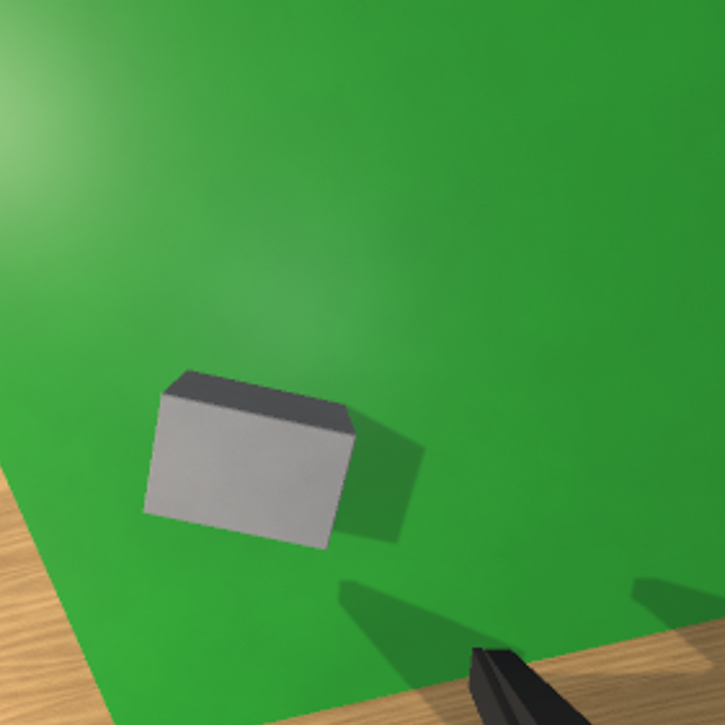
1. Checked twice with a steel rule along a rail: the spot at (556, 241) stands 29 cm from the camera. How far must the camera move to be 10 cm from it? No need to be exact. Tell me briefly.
It works out to 19 cm.
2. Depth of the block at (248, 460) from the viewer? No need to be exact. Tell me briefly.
23 cm.
